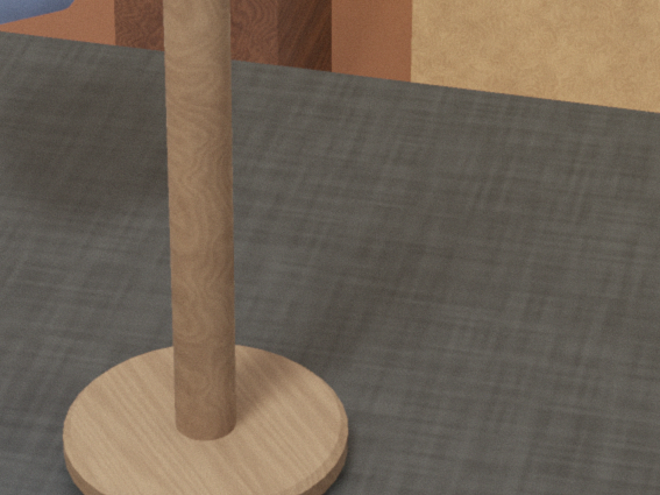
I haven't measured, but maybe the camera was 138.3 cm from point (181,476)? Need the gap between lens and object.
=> 120 cm
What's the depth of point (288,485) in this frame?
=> 119.6 cm
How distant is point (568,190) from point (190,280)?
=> 28.2 cm
